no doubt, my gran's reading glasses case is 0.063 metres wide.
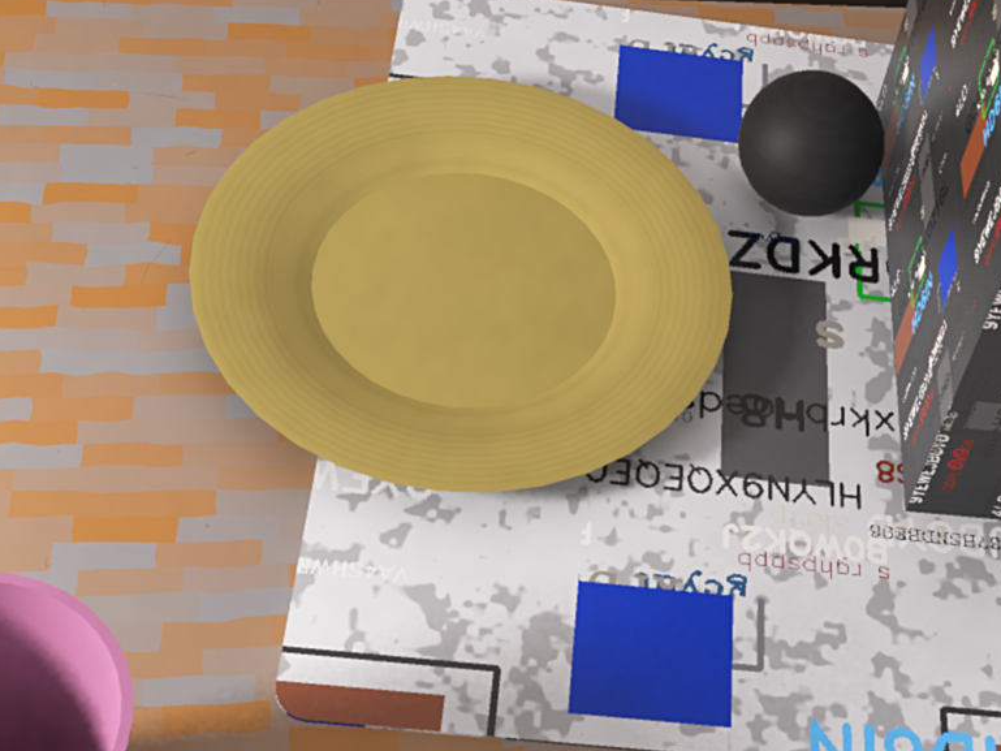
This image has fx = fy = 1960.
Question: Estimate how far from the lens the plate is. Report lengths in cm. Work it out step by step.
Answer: Real span ≈ 19.1 cm
Endpoints: (190, 283), (730, 283)
Span in the image = 730 - 190 = 540 px
Depth = focal length × real span / span in the image = 1960 × 19.1 / 540 = 69.3 cm
